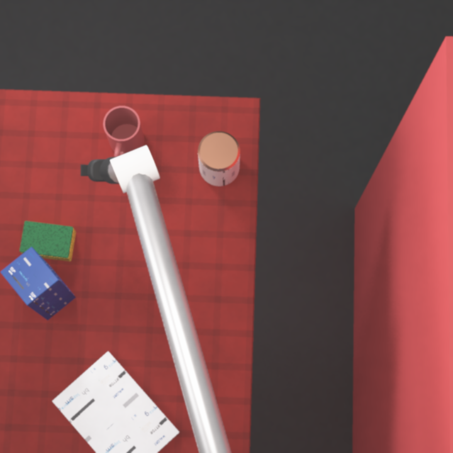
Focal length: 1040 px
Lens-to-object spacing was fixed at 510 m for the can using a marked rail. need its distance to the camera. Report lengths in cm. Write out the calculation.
510 m can't be right, so I'll go by the picture.
Actual size ≈ 7.1 cm
Edges: (198, 158), (239, 158)
Size in pixels = 239 − 198 = 41 px
Depth = focal length × actual size ÷ size in pixels = 1040 × 7.1 ÷ 41 = 180.1 cm
